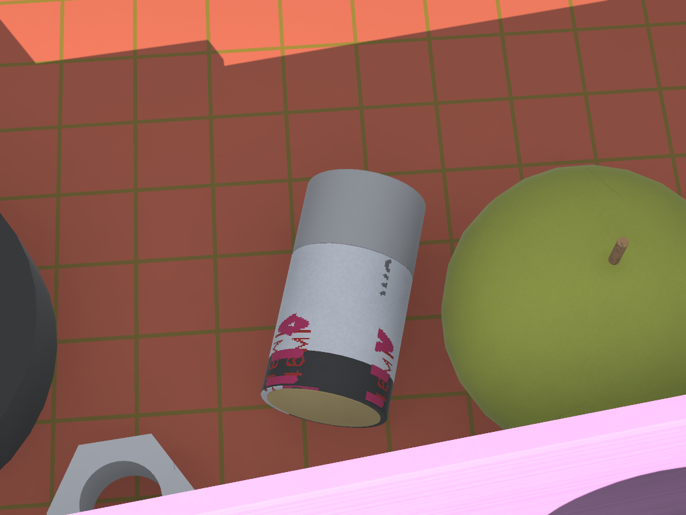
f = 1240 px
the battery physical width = 32 millimetres
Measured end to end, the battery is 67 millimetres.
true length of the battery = 67 millimetres
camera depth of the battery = 310 millimetres
